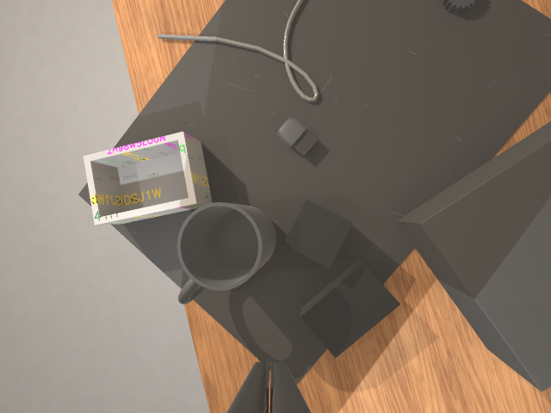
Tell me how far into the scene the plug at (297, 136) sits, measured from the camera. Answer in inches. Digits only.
12.2
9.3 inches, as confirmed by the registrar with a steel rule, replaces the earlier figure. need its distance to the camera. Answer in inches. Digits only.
9.3
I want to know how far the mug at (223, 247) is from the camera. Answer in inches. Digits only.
9.8
